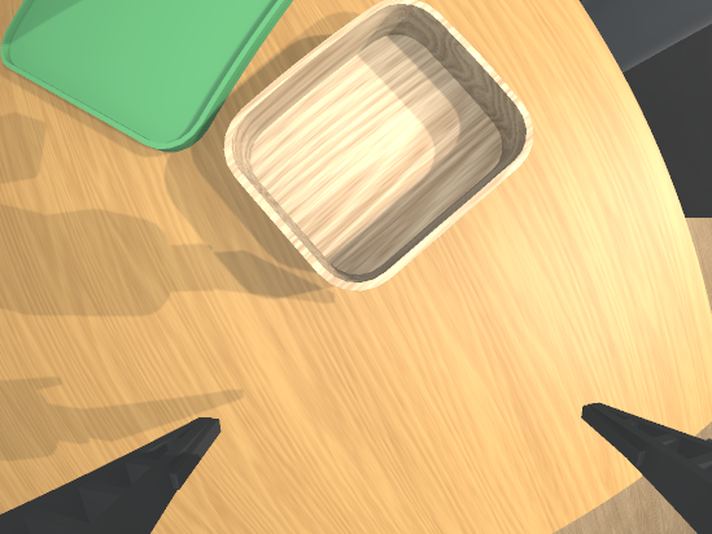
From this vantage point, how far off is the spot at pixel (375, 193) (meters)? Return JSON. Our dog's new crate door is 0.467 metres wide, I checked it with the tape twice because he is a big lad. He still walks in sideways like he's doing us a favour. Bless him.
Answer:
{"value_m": 0.2}
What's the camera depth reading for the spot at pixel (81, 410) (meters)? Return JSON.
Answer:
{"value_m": 0.214}
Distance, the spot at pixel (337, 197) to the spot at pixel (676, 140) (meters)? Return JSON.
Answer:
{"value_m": 0.658}
